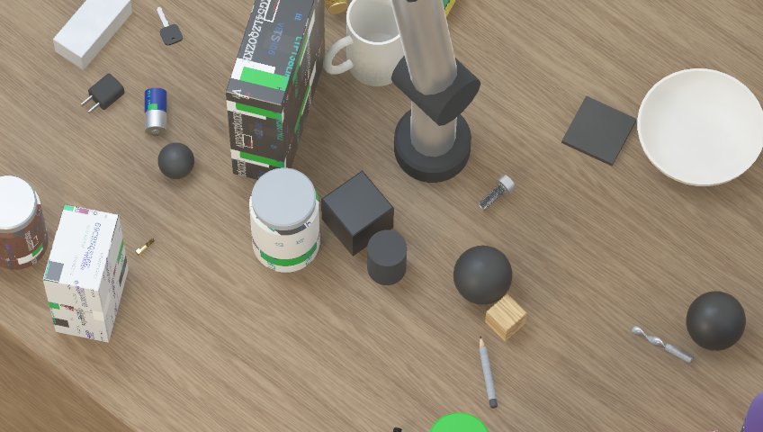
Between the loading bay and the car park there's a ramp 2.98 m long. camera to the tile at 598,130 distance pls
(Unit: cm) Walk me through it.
True size ≈ 6.4 cm
Opposite edges: (573, 119), (623, 142)
Apparent size = √((623 - 573)² + (142 - 119)²) = 55 px
Focal length ≈ 3020 px
Depth = focal length × true size / apparent size = 3020 × 6.4 / 55 = 351.4 cm
